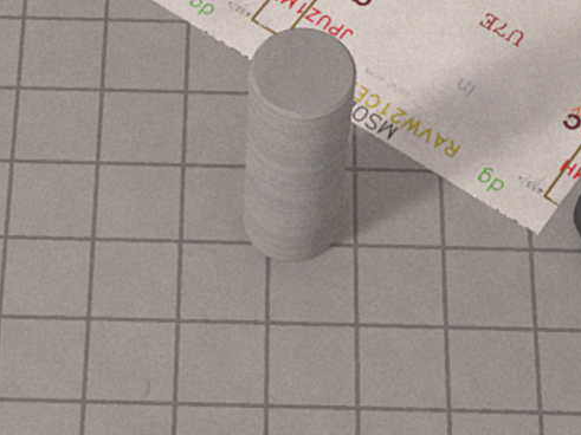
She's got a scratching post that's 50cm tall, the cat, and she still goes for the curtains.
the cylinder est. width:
3cm
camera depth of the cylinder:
56cm
